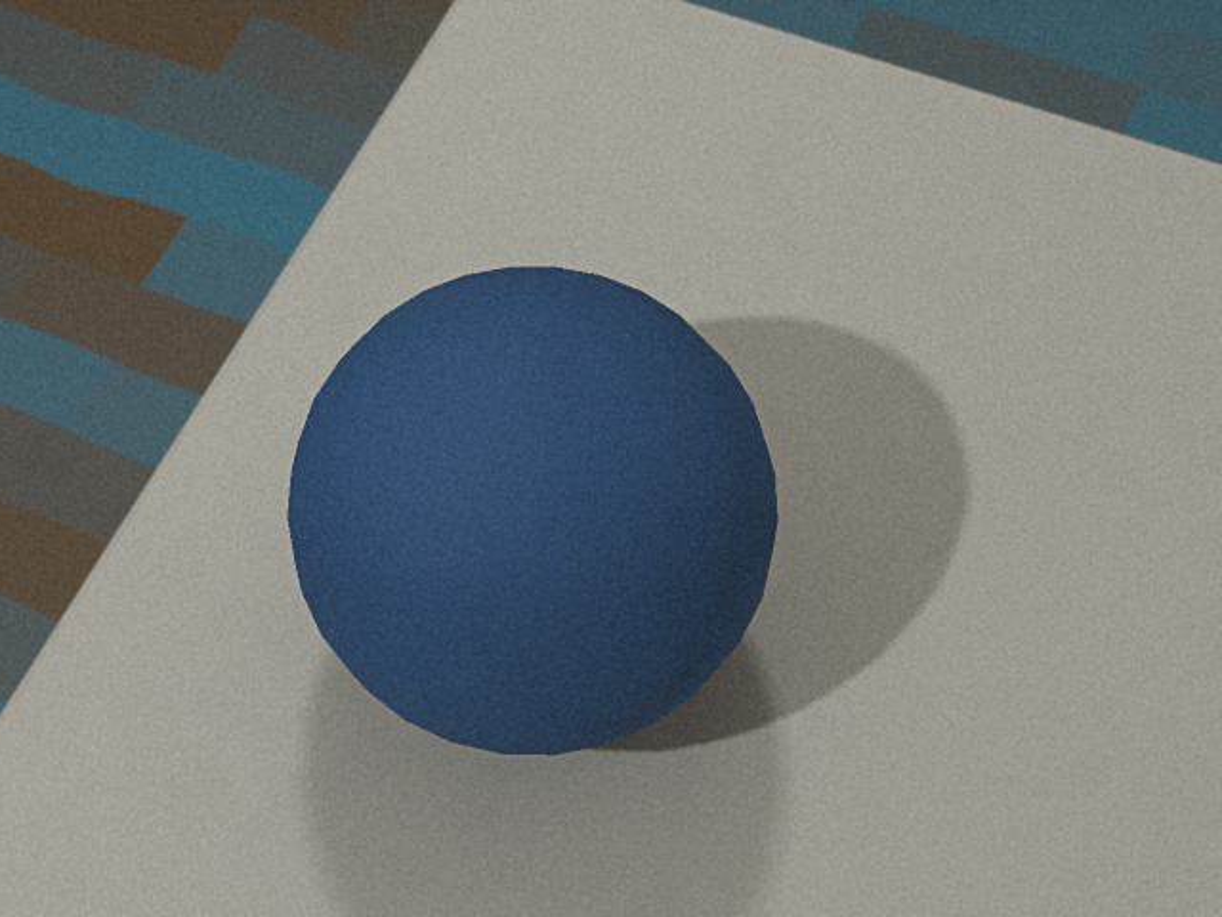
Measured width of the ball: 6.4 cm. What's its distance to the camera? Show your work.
Physical span ≈ 6.4 cm (your figure)
Opposite edges: (359, 339), (704, 683)
Span in pixels = √((704 − 359)² + (683 − 339)²) = 487 px
Focal length ≈ 2090 px
Depth = focal length × physical span / span in pixels = 2090 × 6.4 / 487 = 27.5 cm
